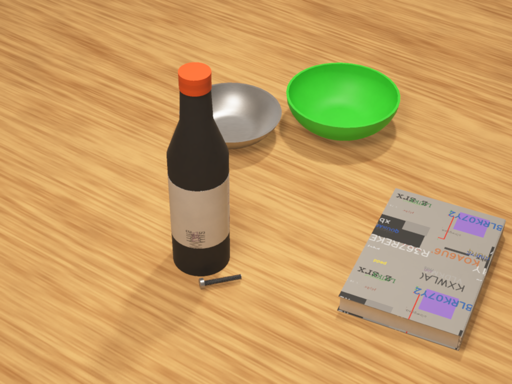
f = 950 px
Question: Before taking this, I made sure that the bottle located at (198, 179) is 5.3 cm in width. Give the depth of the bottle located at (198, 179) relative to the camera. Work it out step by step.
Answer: Actual size ≈ 5.3 cm (your figure)
Edges: (167, 169), (228, 168)
Apparent size = √((228 − 167)² + (169 − 168)²) = 61 px
Depth = focal length × actual size ÷ apparent size = 950 × 5.3 ÷ 61 = 82.5 cm
